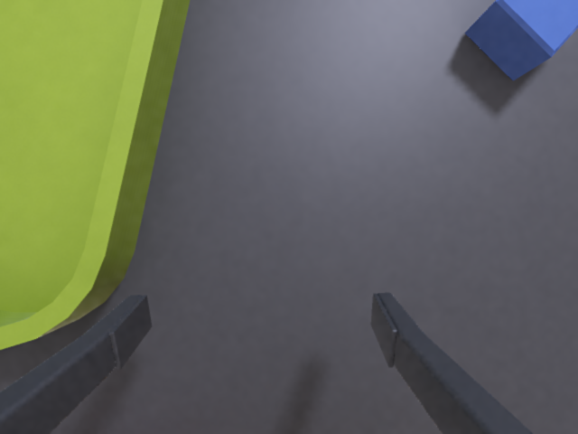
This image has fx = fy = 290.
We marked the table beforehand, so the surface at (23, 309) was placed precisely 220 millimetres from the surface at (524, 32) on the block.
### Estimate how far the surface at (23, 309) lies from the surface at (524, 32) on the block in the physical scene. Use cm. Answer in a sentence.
No need to estimate: it's 22 centimeters.

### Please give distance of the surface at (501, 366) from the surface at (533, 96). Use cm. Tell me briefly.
12.2 centimeters

